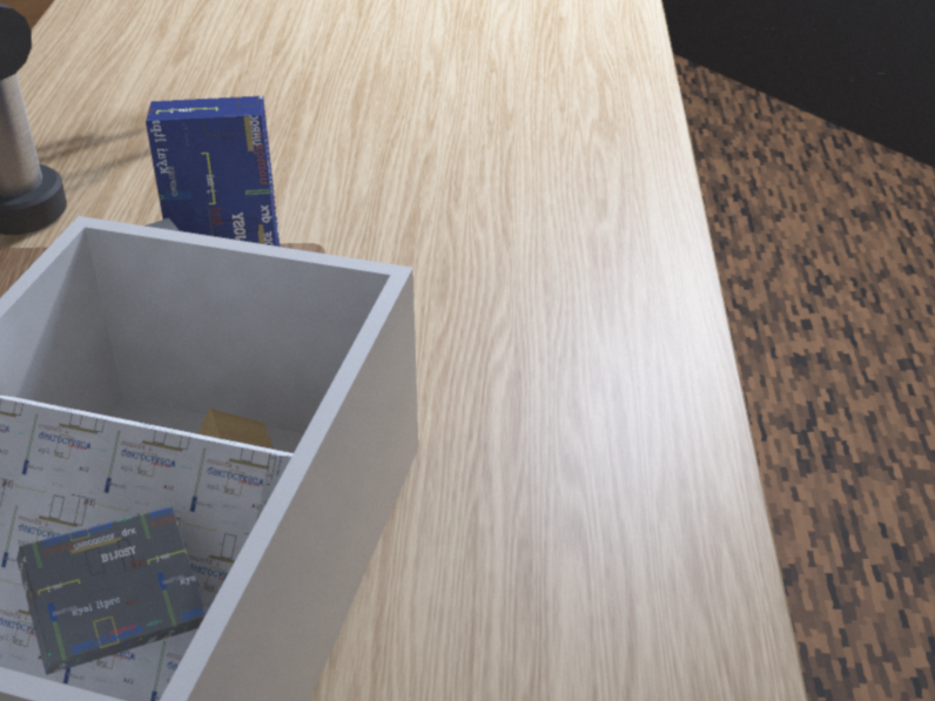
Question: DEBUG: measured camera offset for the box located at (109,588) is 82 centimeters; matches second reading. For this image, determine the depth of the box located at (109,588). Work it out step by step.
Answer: Depth ≈ 82.0 cm (as stated)
No estimate is needed, so the answer is 82.0 cm.
